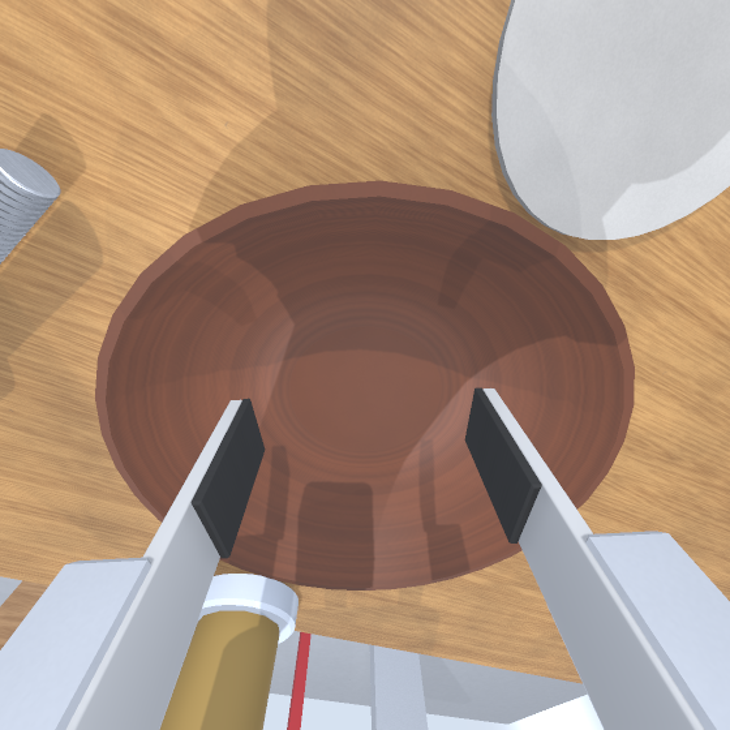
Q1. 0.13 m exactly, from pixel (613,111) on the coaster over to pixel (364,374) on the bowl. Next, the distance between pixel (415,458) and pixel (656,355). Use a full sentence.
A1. The straight-line distance between pixel (415,458) and pixel (656,355) is 0.132 m.

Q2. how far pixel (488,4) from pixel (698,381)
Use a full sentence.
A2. From pixel (488,4) to pixel (698,381) it is 0.193 m.

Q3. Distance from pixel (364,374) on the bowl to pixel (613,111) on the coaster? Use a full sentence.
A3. Pixel (613,111) on the coaster and pixel (364,374) on the bowl are 0.13 m apart.

